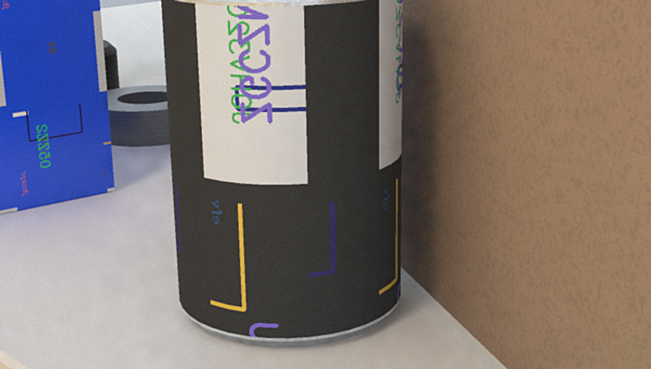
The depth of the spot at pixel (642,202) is 0.23 m.
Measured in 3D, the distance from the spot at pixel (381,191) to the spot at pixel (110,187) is 0.19 m.
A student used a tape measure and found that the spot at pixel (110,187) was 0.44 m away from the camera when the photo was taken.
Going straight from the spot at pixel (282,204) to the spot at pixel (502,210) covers 0.06 m.
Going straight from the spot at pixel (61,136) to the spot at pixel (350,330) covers 0.18 m.
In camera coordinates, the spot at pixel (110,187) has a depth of 0.44 m.
